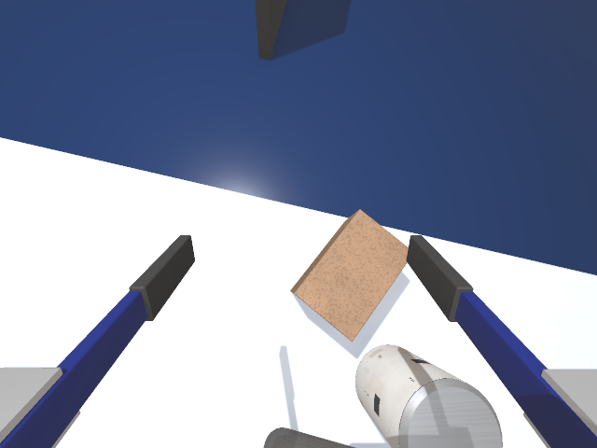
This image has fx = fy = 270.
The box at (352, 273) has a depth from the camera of 25.1 cm.
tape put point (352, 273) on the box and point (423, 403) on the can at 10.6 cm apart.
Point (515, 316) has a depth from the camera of 31.7 cm.
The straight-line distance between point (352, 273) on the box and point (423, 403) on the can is 10.6 cm.
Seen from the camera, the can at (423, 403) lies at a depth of 18.6 cm.
